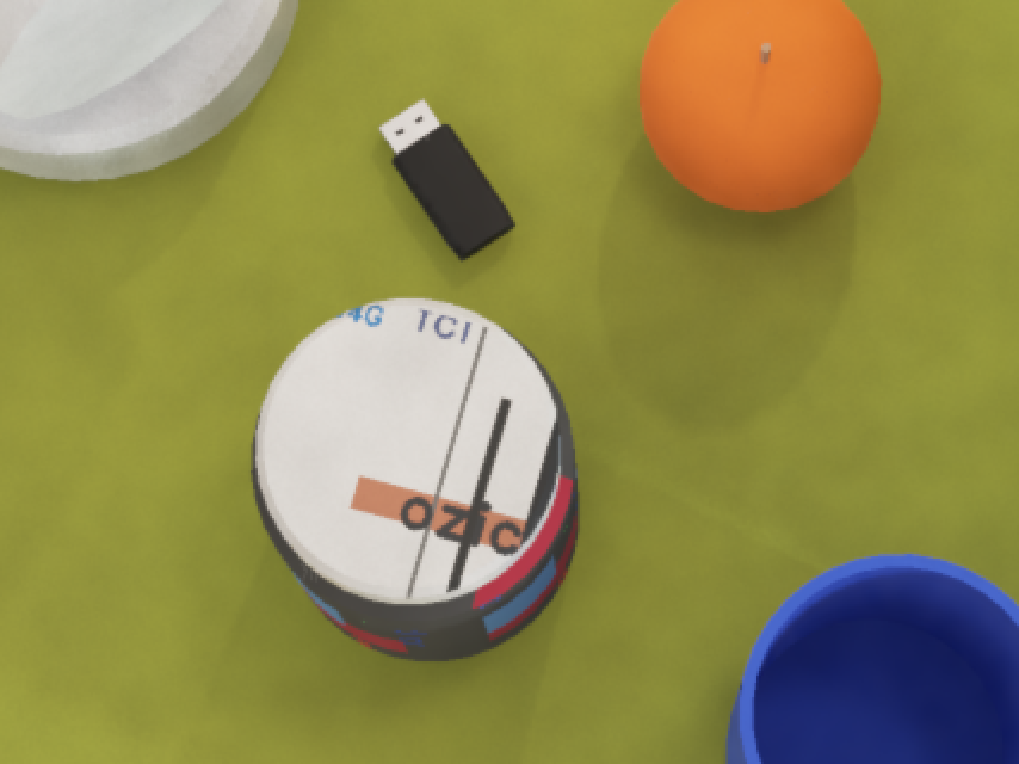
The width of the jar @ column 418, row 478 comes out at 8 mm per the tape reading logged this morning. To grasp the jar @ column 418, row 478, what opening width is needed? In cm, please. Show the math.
8 mm can't be right, so I'll go by the picture.
Distance from the camera ≈ 79.0 cm
Edges: (254, 479), (576, 479)
Span in pixels = 576 − 254 = 322 px
Focal length ≈ 3390 px
Physical span = distance from the camera × span in pixels / focal length = 79.0 × 322 / 3390 = 7.5 cm
